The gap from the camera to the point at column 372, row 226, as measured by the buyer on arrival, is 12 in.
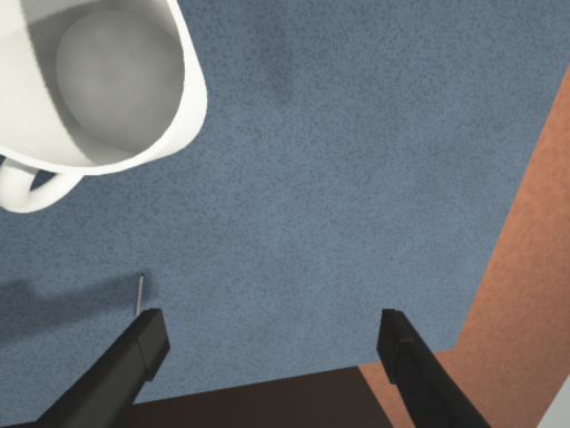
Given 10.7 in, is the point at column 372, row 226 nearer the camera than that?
No

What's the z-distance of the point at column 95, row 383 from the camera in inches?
4.1

